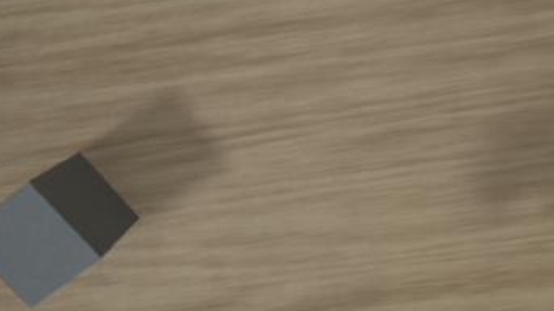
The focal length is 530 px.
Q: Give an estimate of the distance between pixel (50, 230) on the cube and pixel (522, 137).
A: ~5.1 inches.
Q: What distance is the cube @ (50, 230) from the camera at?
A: ~5.7 inches.
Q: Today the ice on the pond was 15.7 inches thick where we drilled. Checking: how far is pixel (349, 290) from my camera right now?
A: ~6.6 inches.
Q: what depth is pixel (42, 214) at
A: ~5.6 inches.
